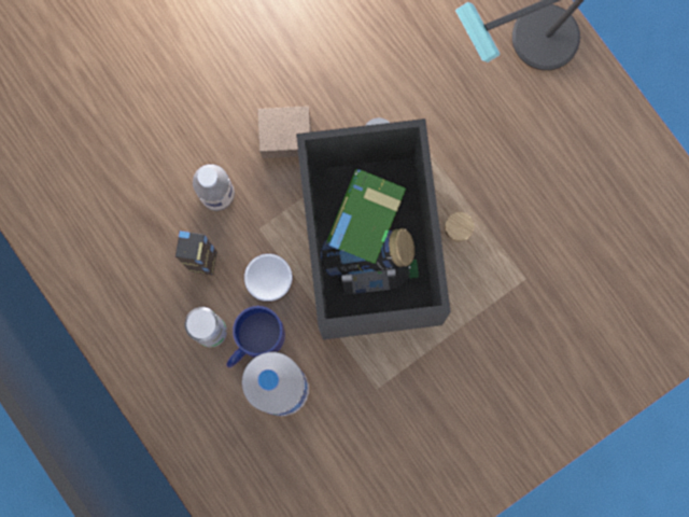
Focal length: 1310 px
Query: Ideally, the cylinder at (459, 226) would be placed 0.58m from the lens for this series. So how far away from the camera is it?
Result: roughly 2.18m
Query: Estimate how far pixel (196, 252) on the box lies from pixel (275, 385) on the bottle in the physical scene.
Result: roughly 0.28m
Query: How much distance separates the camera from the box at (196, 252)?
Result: roughly 2.02m
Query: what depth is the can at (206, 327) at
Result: roughly 2.05m
